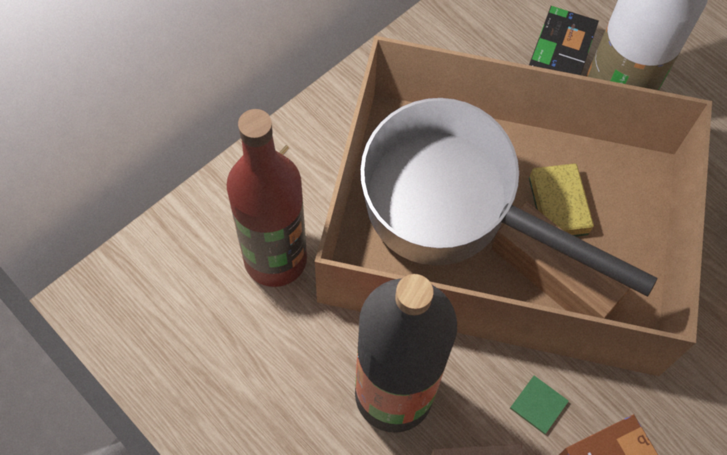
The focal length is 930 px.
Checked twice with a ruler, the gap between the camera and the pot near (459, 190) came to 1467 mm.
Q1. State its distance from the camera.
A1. 1467 mm

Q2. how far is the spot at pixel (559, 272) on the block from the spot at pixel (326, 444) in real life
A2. 435 mm

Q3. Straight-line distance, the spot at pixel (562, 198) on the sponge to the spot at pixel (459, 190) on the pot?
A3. 176 mm

